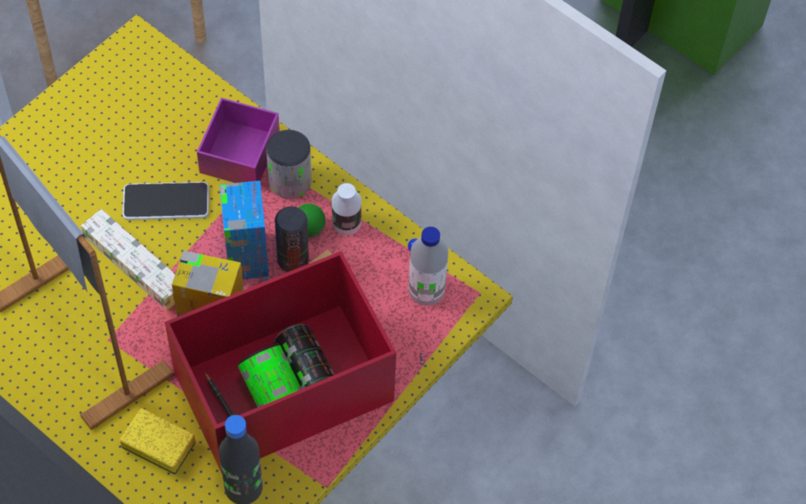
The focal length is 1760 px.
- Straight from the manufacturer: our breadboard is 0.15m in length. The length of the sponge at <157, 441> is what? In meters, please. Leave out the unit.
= 0.11
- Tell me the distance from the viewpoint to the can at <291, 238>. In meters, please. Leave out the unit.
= 2.85
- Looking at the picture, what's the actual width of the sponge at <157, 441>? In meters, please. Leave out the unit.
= 0.07
